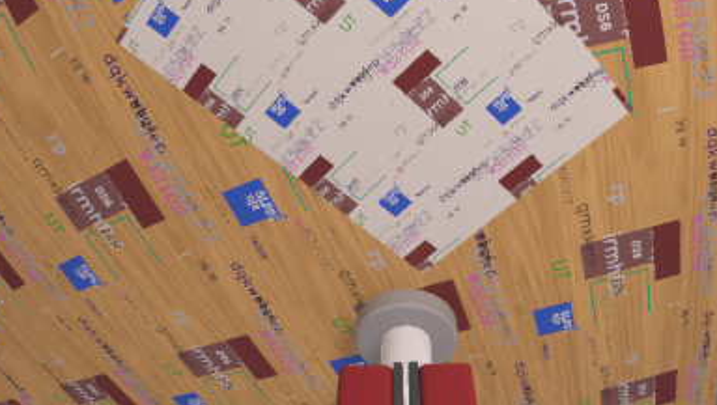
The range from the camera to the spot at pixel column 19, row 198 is 0.42 metres.
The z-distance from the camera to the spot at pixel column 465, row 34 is 0.33 metres.
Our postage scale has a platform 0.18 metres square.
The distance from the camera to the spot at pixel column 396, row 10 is 0.33 metres.
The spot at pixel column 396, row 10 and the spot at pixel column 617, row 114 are 0.17 metres apart.
